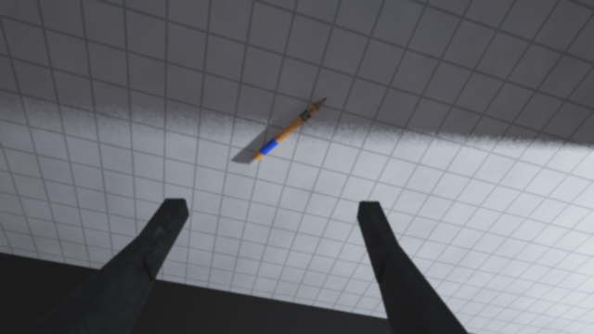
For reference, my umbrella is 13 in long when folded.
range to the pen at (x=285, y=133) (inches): 9.6
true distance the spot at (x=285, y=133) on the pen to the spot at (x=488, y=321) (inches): 18.2
